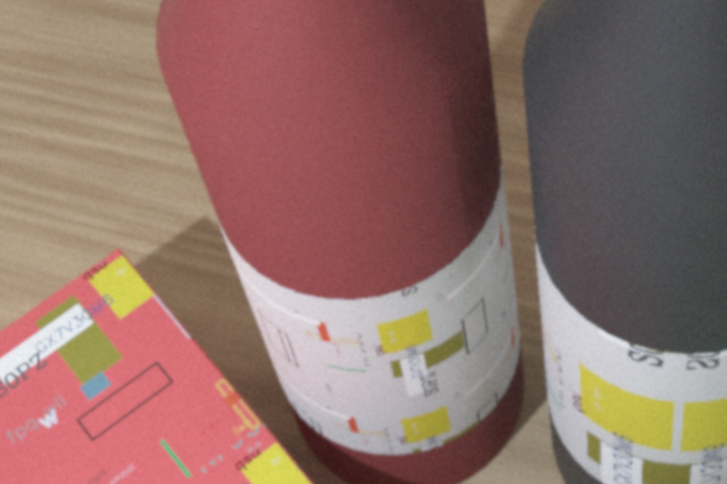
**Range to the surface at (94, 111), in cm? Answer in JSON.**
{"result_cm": 75.1}

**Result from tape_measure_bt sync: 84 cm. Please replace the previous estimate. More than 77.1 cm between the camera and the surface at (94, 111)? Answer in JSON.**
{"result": true}

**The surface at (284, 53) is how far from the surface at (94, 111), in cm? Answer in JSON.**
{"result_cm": 37.2}

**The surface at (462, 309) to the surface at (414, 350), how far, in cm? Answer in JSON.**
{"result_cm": 2.2}

